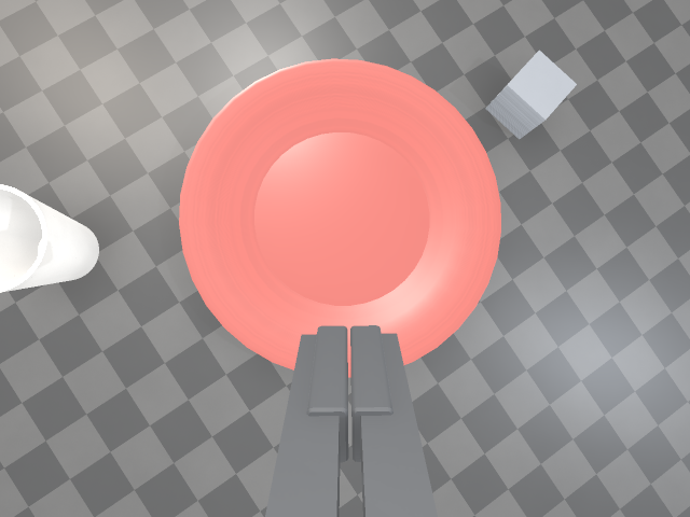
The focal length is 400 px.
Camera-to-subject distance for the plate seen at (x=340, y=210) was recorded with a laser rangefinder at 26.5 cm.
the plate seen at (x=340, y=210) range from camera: 26.5 cm.
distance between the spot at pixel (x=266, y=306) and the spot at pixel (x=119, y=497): 14.6 cm.
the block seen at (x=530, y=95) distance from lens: 25 cm.
